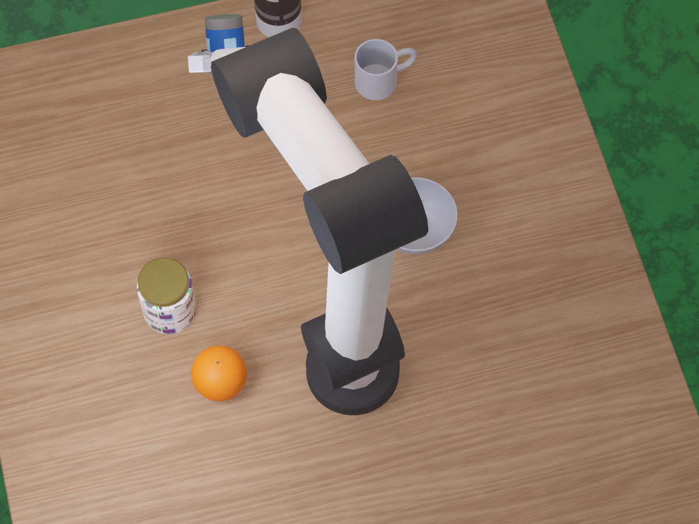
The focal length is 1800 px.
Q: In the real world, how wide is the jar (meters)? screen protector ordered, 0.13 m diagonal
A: Approx. 0.08 m.
